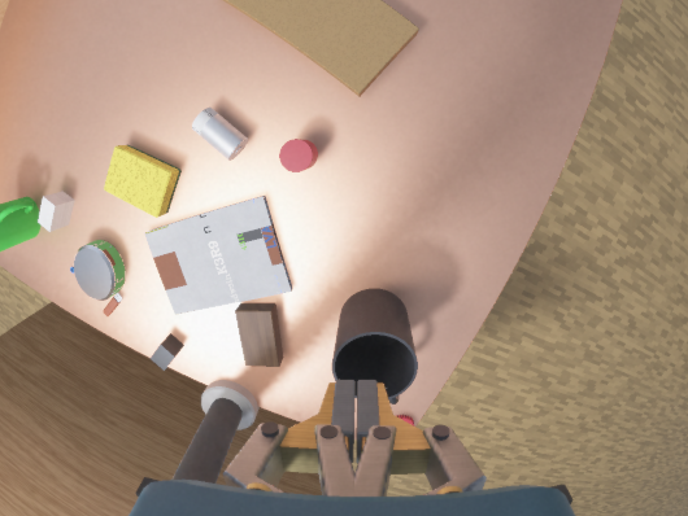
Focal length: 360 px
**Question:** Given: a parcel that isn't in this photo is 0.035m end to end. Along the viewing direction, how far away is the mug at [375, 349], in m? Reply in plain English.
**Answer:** The camera is separated from the mug at [375, 349] by 0.47m.

